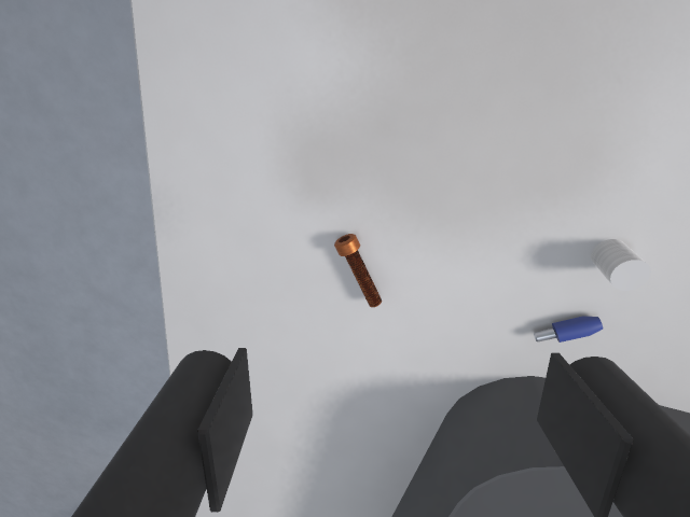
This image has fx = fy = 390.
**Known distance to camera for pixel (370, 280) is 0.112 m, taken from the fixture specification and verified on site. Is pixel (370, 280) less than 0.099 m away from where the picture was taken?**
no

